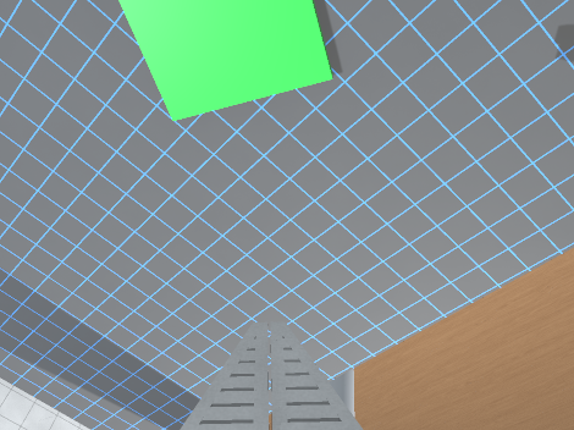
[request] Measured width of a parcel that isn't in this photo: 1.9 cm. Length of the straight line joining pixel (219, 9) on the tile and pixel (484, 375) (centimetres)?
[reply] around 167.7 cm
